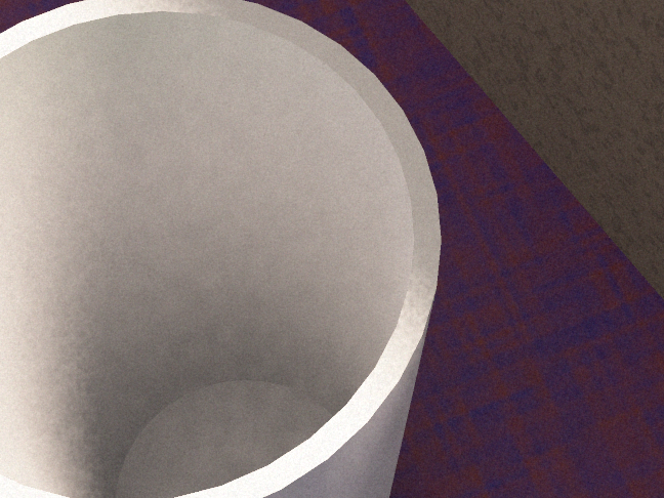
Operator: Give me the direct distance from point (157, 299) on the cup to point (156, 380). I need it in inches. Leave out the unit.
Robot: 0.9
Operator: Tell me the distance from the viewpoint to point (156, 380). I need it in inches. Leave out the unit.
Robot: 11
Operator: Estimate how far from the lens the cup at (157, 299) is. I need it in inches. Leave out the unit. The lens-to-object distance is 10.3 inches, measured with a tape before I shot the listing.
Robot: 10.3
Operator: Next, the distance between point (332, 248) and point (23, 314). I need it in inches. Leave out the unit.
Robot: 1.7
